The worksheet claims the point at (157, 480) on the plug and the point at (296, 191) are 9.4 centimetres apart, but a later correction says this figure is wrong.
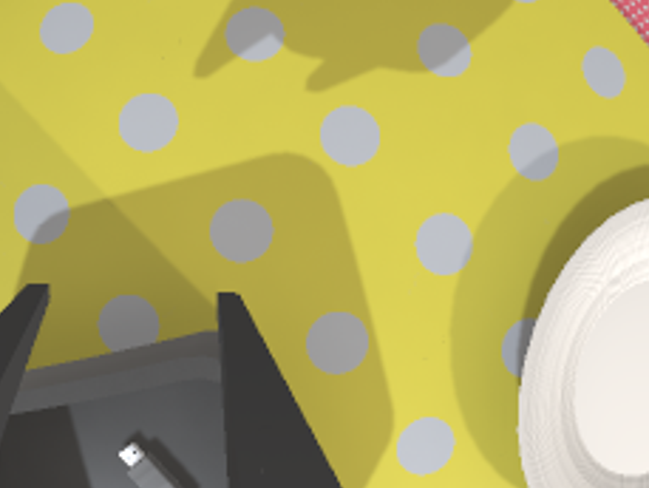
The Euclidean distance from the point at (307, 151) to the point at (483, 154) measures 7.3 centimetres.
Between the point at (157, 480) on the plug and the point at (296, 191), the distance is 12.2 centimetres.
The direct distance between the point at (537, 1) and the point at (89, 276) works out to 22.8 centimetres.
